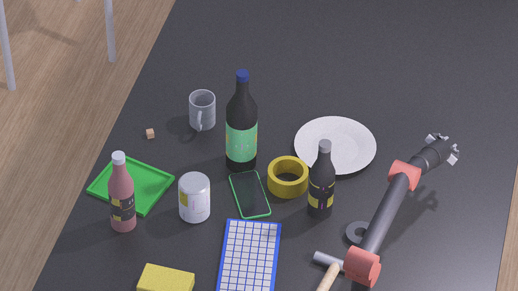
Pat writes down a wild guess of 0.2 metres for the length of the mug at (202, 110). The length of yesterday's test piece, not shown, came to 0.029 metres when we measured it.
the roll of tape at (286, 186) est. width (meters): 0.1
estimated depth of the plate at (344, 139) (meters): 3.3
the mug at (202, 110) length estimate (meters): 0.1
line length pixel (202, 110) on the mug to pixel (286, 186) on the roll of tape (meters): 0.3
